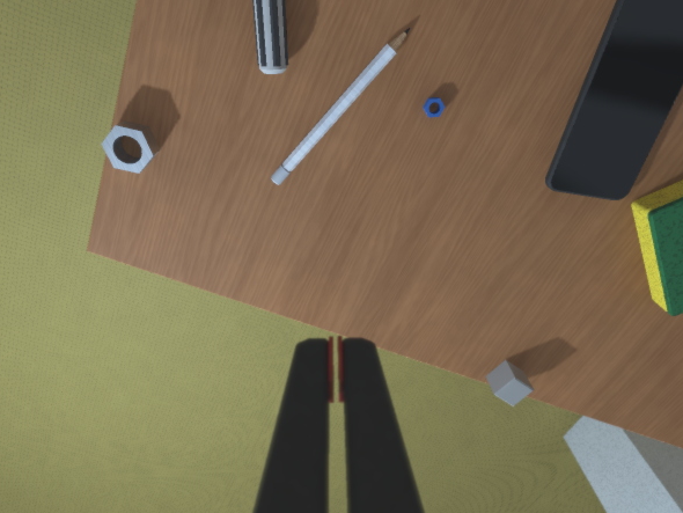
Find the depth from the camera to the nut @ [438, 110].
0.34m.
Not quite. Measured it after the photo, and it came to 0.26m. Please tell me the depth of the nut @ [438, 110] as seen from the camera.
0.26m.
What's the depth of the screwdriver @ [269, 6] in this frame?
0.221m.
